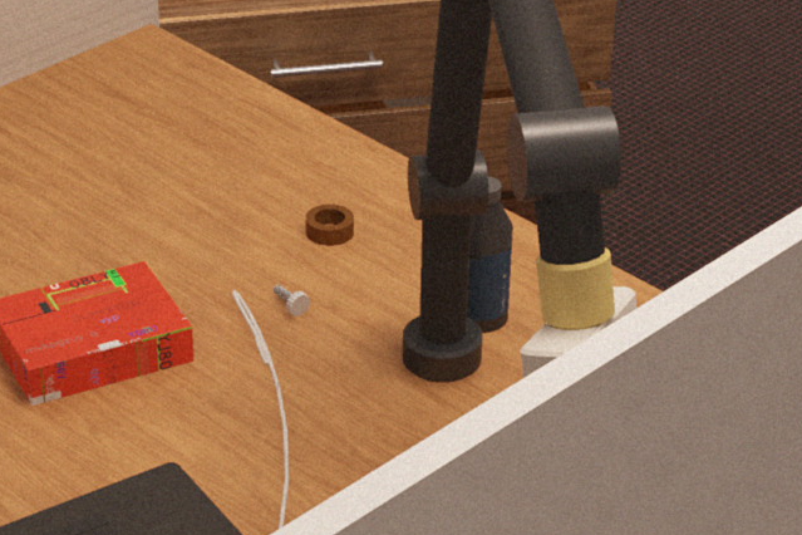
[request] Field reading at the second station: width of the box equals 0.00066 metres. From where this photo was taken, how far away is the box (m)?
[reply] 2.02 metres
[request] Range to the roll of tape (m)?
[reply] 2.24 metres
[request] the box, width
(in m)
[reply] That 0.00066 metres doesn't fit this picture. I'd estimate 0.17 metres.
